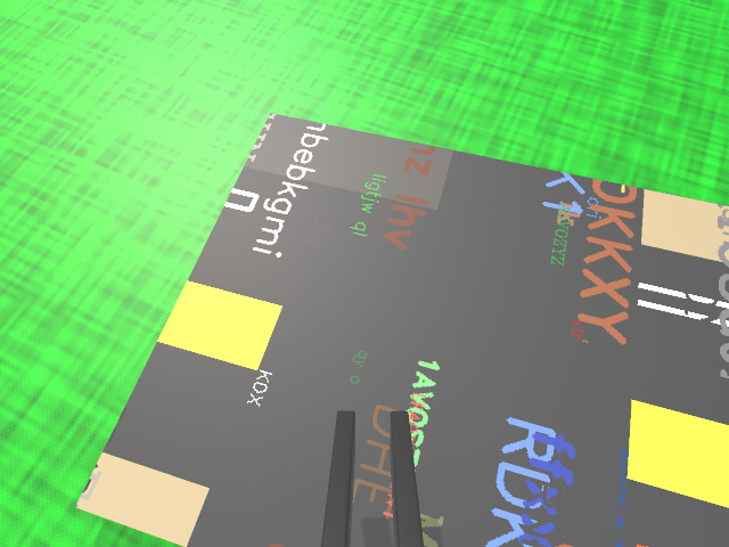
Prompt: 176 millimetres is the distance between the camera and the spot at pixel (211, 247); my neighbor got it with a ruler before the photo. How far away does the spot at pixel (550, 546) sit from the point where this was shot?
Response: Roughly 132 millimetres

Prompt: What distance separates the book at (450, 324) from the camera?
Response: Roughly 160 millimetres

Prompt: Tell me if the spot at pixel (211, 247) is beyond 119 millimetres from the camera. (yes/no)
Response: Yes

